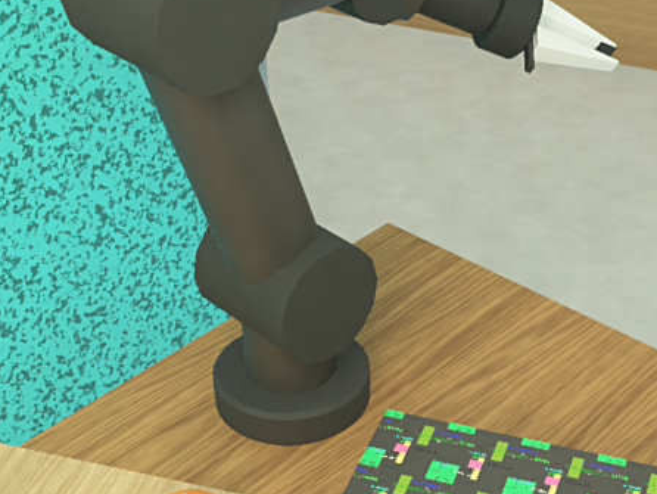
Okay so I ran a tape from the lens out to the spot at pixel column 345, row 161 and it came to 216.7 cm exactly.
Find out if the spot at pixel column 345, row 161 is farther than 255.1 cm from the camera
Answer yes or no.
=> no
